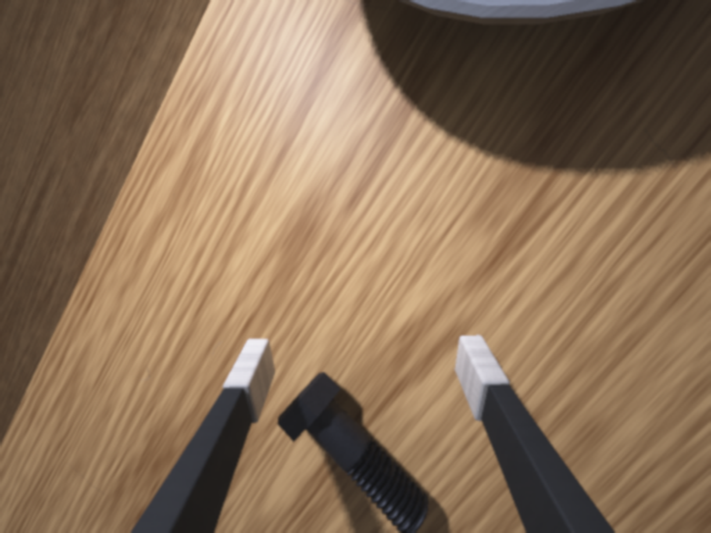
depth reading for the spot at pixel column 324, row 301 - 12.9 cm
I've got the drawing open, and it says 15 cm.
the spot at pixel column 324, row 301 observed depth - 15 cm
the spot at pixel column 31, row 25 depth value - 131.9 cm
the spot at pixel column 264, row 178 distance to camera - 15.7 cm
